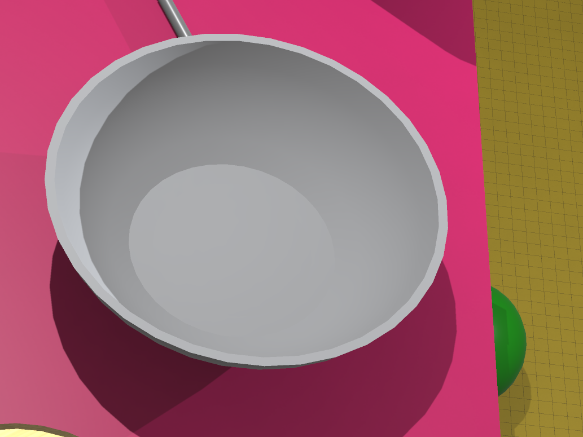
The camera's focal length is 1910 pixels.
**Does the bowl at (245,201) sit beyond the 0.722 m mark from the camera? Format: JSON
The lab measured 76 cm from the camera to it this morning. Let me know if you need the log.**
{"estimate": true}

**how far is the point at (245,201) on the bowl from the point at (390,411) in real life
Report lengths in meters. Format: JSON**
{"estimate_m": 0.105}

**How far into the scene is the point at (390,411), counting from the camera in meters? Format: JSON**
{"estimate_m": 0.722}

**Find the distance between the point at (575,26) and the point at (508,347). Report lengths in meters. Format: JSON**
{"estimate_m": 0.38}

